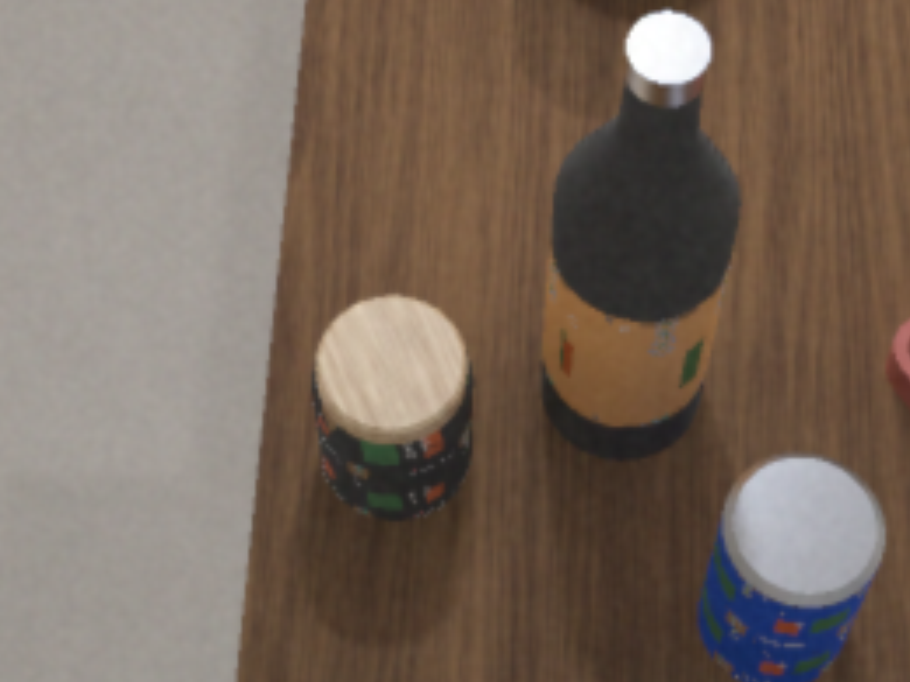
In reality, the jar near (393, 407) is 0.066 meters wide.
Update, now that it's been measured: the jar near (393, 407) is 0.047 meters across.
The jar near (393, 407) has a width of 0.047 meters.
